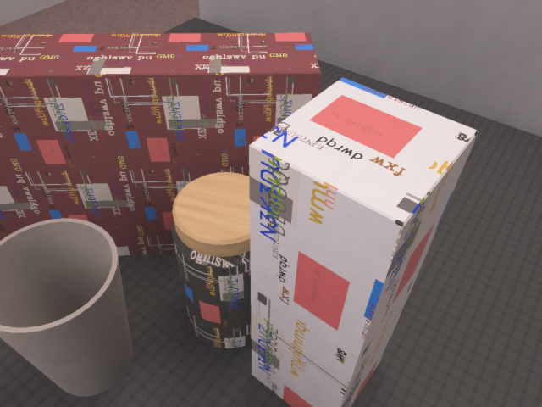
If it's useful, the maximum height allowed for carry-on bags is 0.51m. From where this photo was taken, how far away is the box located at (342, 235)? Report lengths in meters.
0.178 m

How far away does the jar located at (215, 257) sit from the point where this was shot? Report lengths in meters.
0.271 m

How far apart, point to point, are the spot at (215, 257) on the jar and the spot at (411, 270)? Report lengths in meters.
0.112 m

